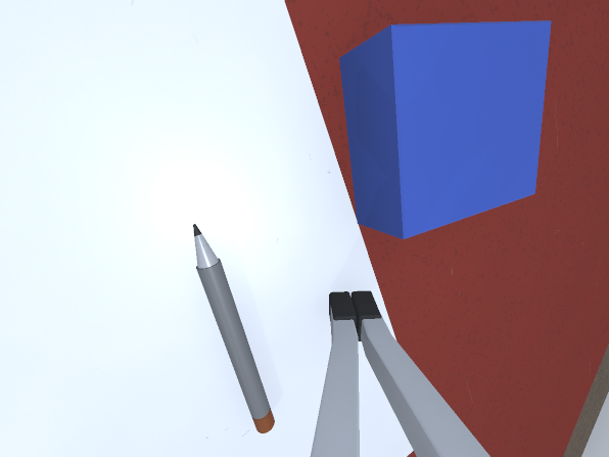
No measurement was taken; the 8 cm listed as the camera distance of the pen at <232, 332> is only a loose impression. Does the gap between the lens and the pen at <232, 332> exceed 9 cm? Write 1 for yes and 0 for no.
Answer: 1
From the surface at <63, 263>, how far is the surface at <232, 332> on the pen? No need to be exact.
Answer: 6 cm
